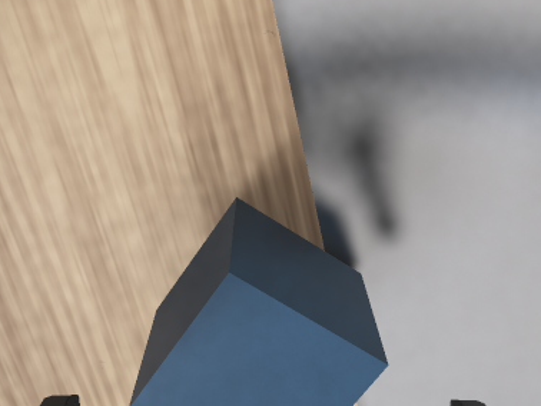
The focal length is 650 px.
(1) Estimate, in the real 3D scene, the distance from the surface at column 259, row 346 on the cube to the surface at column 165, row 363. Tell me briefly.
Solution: Roughly 23 mm in a straight line.
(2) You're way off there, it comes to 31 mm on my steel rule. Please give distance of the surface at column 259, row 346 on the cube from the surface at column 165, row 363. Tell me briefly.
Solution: Straight line: 31 mm.
